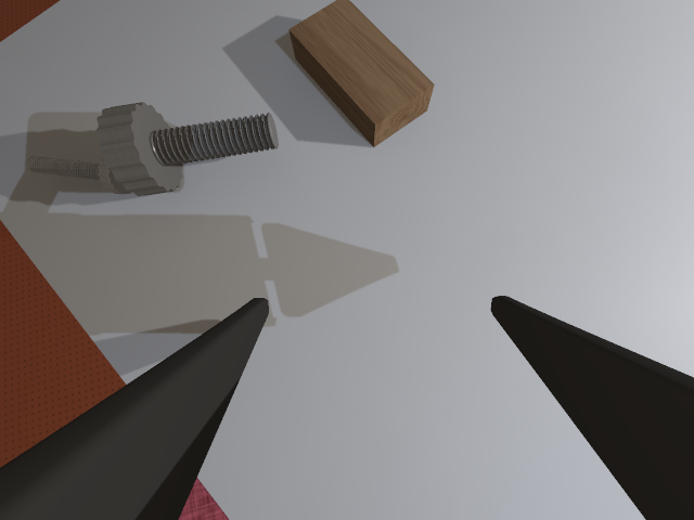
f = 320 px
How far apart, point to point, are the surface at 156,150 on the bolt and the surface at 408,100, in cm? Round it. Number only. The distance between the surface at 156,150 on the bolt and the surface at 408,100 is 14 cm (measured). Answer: 14
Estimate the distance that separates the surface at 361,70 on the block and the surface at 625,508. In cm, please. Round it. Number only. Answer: 26
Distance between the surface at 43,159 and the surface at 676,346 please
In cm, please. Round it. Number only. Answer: 36
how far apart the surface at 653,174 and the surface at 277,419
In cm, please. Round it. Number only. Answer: 25
